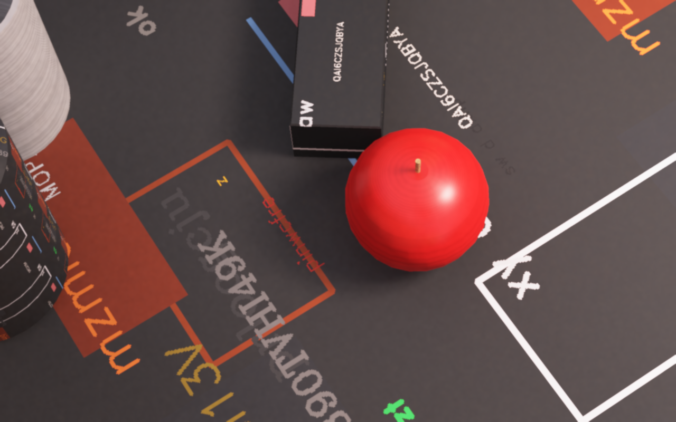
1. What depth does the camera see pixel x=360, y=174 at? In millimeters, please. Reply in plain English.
The z-distance from the camera to pixel x=360, y=174 is 680 millimetres.
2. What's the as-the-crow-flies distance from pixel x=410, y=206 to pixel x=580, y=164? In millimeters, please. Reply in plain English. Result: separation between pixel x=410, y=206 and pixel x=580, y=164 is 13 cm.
A straight line from pixel x=410, y=206 to pixel x=580, y=164 would be 130 millimetres long.
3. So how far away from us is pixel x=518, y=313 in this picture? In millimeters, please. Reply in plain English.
The depth of pixel x=518, y=313 is 757 millimetres.
